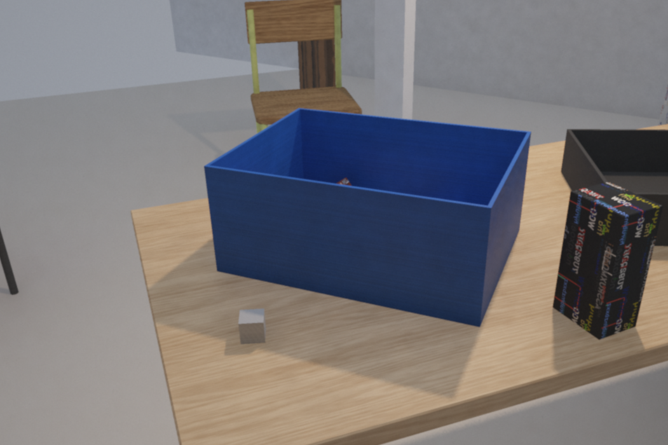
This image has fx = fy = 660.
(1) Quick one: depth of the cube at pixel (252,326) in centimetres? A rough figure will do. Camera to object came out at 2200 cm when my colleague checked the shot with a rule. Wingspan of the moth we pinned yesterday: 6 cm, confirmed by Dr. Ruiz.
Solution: About 82 cm, going by the photo. Is 2200 cm a typo?
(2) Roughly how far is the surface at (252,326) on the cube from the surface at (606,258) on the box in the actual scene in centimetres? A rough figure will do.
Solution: 44 cm
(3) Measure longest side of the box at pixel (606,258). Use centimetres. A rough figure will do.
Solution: 18 cm
